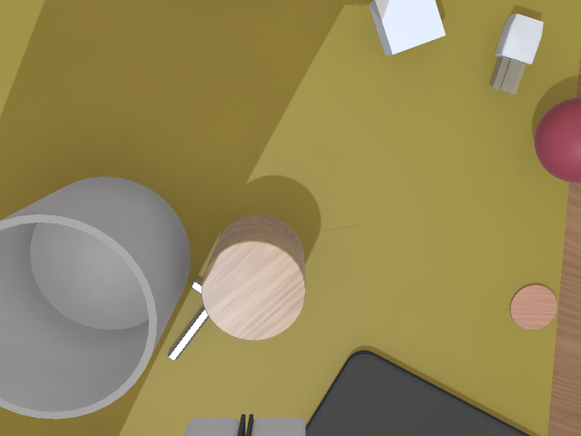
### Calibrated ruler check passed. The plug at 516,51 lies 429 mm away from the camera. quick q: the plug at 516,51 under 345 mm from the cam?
No.

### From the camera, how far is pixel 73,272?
472 mm.

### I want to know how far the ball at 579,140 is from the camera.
406 mm.

